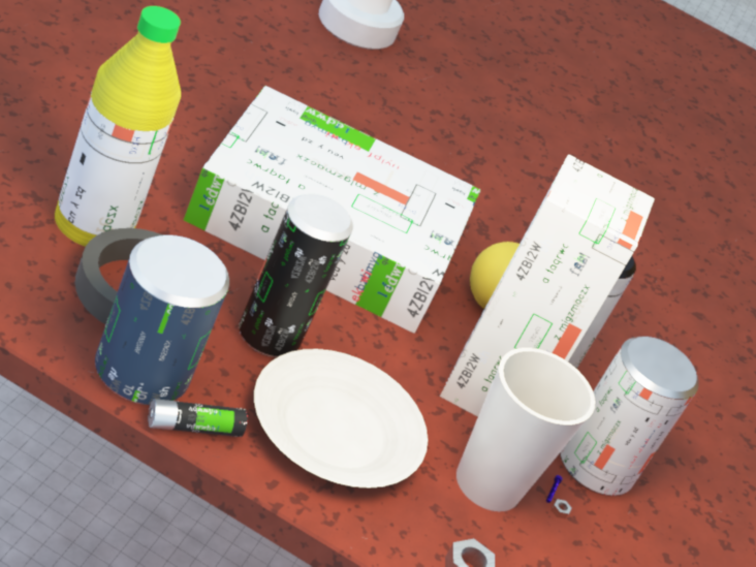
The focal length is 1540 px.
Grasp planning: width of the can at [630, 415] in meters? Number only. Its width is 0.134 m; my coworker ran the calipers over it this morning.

0.134

